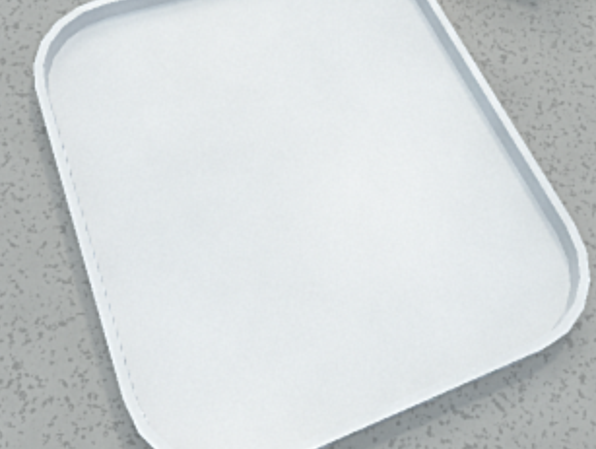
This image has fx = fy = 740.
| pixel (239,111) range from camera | 0.259 m |
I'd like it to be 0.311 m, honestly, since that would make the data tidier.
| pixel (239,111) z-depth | 0.259 m |
